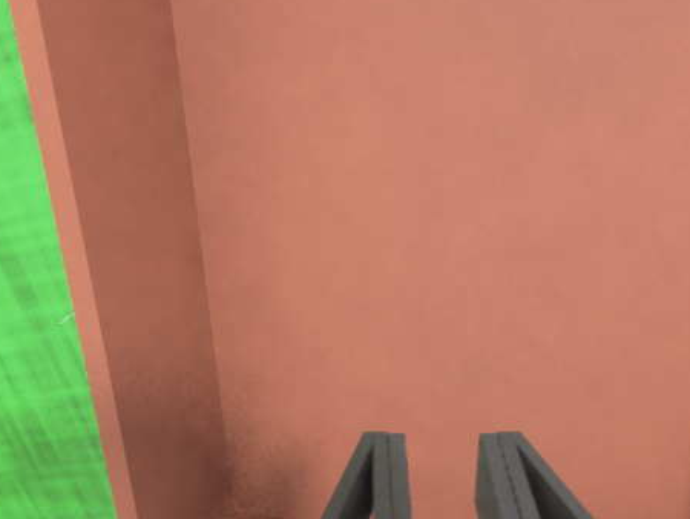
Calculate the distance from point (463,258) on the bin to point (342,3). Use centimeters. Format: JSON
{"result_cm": 6.7}

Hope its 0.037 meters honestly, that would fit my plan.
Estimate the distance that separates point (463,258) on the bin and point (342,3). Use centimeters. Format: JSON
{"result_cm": 6.7}

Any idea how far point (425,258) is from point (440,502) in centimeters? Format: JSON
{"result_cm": 7.7}

